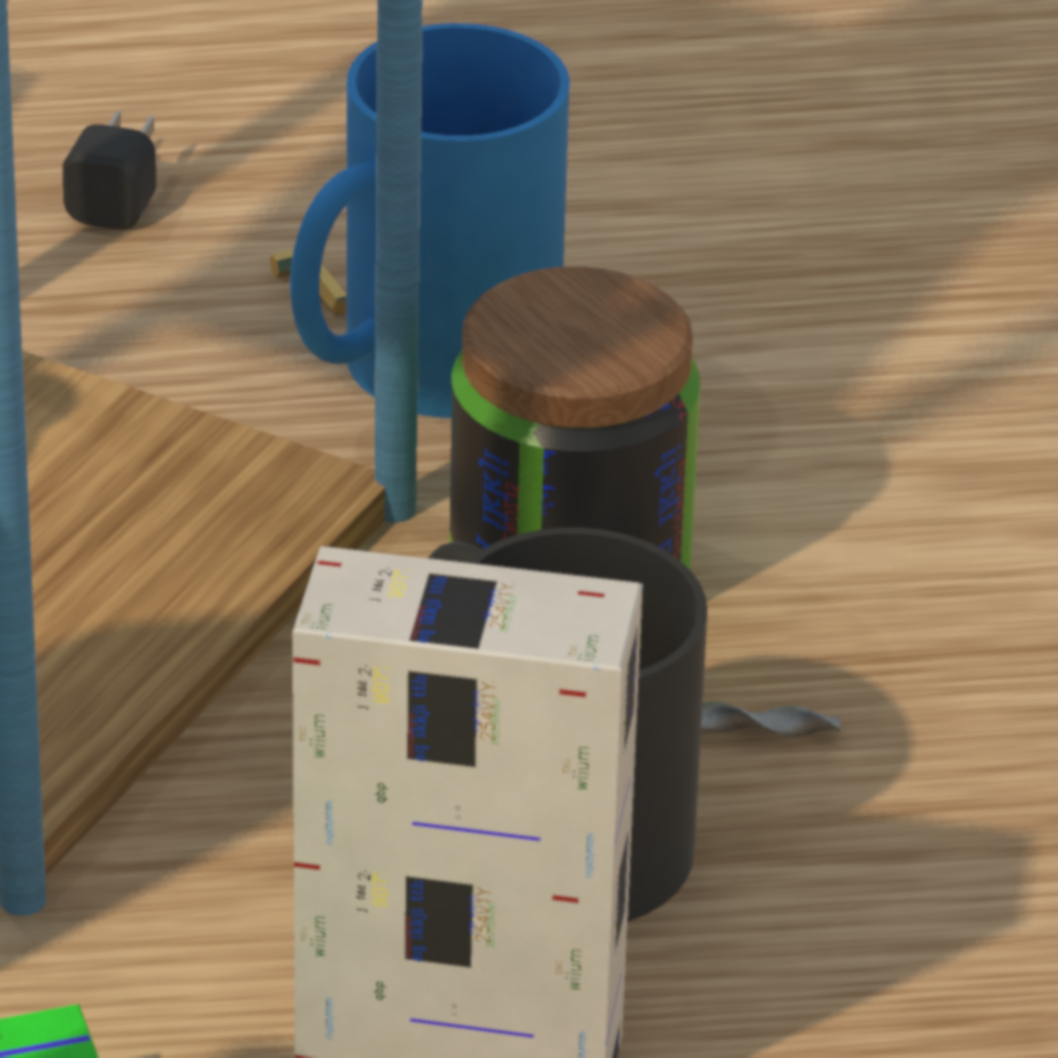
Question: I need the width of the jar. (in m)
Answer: About 0.08 m.

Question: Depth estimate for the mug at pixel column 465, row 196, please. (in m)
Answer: Maybe 1.71 m.

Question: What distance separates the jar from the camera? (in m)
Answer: Approximately 1.61 m.

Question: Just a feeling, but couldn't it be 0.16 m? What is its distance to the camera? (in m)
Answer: I'd say 1.61 m.

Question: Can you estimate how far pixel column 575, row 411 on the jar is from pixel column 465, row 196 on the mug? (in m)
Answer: Around 0.13 m.

